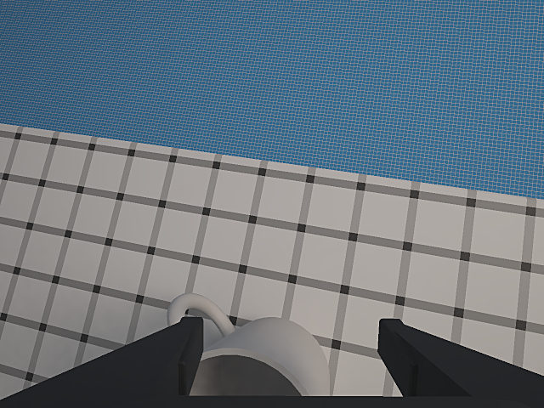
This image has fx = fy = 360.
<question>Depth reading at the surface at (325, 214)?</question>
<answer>289 mm</answer>
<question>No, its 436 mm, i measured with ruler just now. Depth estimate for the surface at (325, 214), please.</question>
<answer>436 mm</answer>
